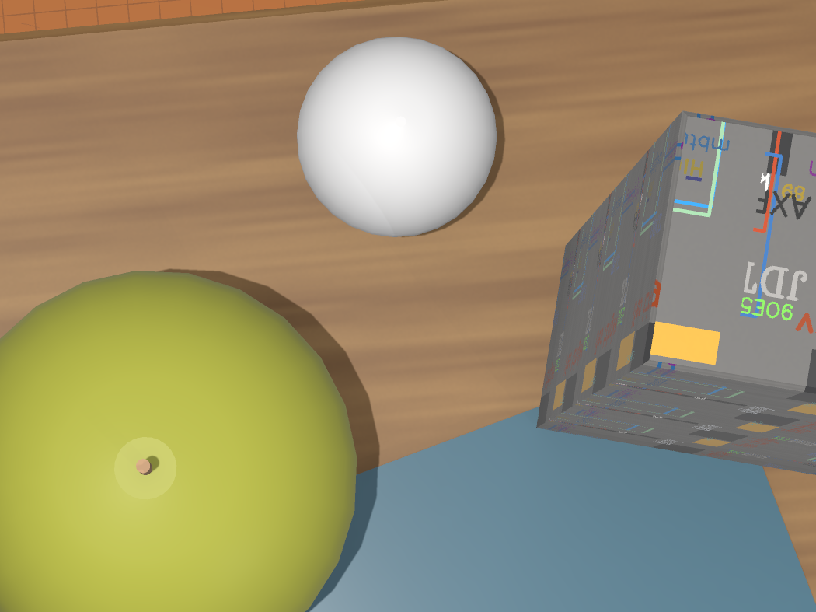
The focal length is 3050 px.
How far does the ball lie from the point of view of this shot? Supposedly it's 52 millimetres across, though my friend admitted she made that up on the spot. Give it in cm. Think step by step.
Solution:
True span ≈ 3.9 cm
Endpoints: (326, 207), (466, 66)
Span in pixels = sqrt((466 - 326)^2 + (207 - 66)^2) = 199 px
Distance = focal length * true span / span in pixels = 3050 * 3.9 / 199 = 59.8 cm
